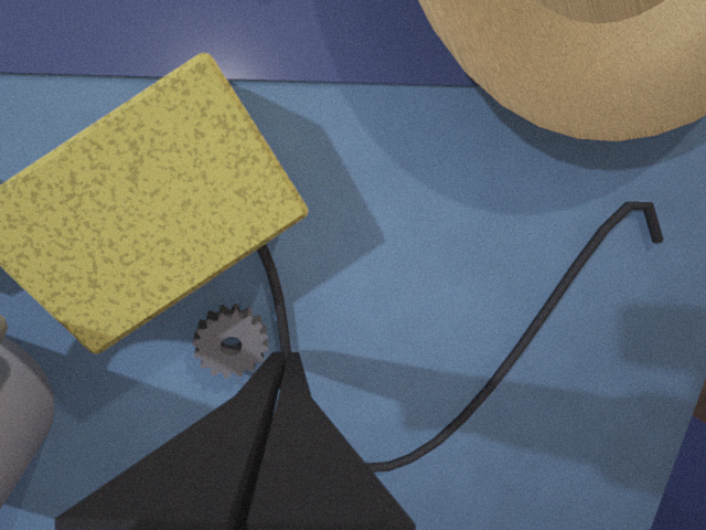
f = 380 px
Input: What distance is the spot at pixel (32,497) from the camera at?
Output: Around 16.3 centimetres
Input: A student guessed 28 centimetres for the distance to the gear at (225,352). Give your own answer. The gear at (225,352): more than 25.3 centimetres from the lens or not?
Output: No
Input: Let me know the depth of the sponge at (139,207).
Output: Around 11 centimetres
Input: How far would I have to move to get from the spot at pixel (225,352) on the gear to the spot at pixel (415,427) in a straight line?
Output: Around 11.5 centimetres
